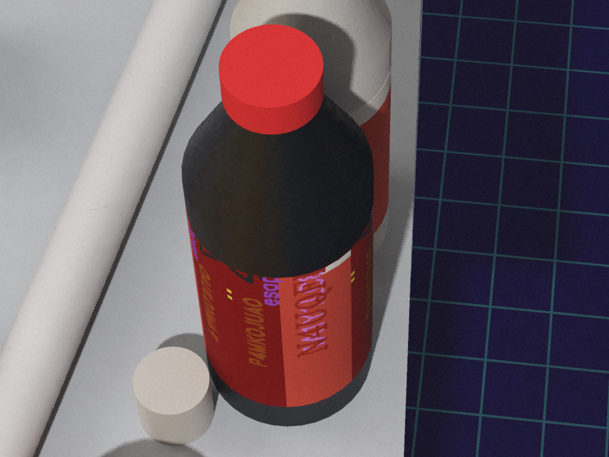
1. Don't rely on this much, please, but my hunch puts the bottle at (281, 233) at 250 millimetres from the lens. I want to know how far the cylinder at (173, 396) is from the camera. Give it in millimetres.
I'd estimate 655 millimetres.
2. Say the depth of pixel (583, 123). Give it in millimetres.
1888 millimetres or so.
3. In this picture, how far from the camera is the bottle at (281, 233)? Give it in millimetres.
Maybe 573 millimetres.
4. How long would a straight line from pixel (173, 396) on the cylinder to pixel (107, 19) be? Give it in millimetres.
That's roughly 189 millimetres.
